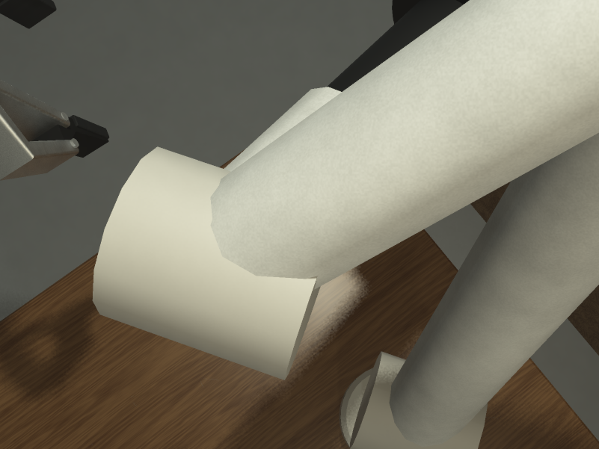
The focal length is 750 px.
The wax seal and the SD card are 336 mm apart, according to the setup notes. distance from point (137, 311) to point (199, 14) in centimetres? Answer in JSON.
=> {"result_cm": 140.7}
